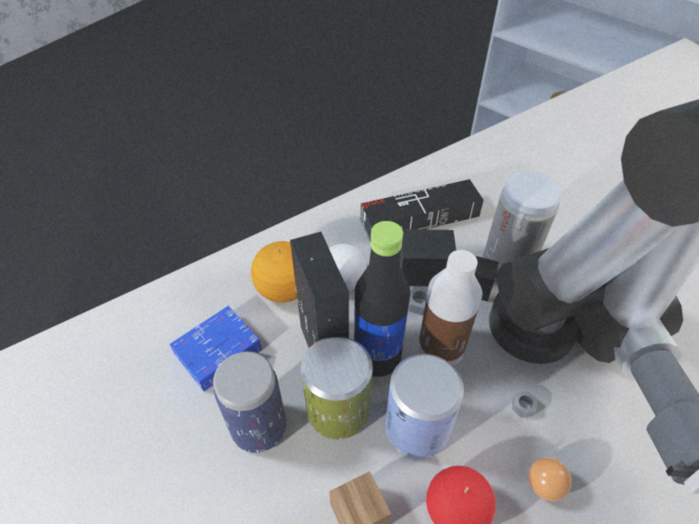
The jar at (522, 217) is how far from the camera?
680 millimetres
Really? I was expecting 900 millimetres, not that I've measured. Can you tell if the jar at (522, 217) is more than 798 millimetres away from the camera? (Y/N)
N
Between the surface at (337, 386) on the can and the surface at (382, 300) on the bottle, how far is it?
98 millimetres
